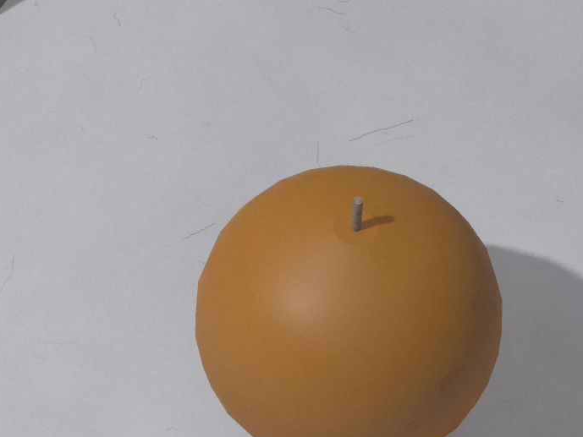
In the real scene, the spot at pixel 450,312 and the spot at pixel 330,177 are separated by 1.8 inches, point to point.
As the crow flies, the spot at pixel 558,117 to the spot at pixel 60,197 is 5.4 inches.
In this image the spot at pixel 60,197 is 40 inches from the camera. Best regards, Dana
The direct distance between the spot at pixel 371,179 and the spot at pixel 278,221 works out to 1.1 inches.
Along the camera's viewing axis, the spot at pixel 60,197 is 40 inches out.
